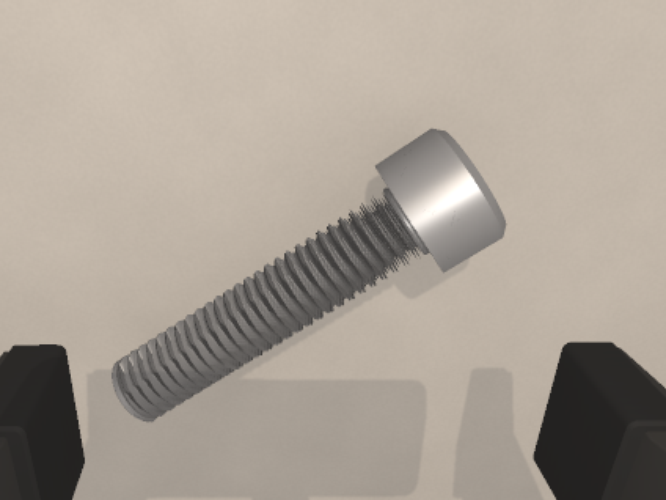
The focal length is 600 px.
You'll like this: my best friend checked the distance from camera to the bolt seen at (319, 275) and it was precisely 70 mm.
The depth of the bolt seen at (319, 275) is 70 mm.
